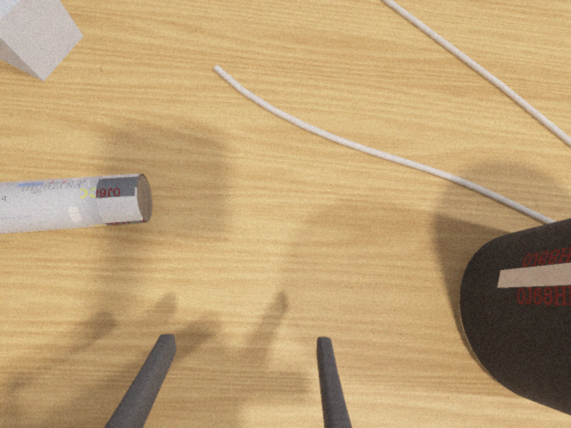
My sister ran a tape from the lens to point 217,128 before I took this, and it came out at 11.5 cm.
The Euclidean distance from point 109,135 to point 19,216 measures 3.8 cm.
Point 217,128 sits 11.5 cm from the camera.
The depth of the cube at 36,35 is 10.3 cm.
